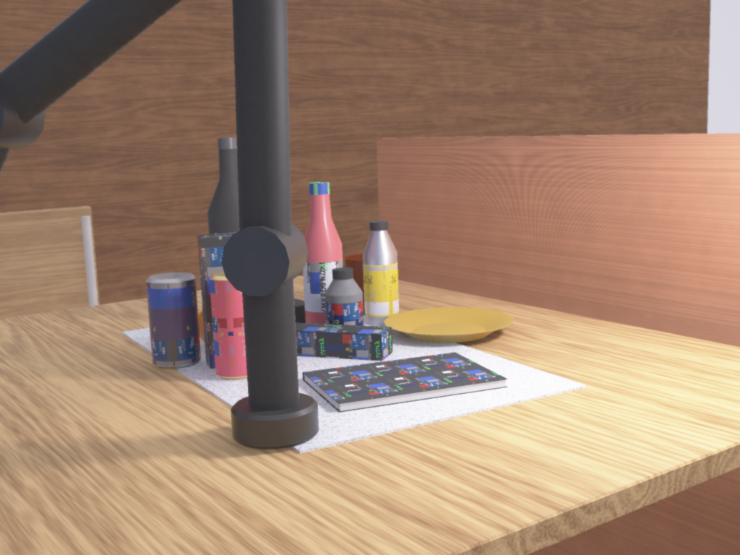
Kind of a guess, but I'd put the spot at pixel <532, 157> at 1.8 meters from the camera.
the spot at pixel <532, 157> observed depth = 1.657 meters.
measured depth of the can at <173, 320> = 1.205 meters.
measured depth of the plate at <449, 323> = 1.415 meters.
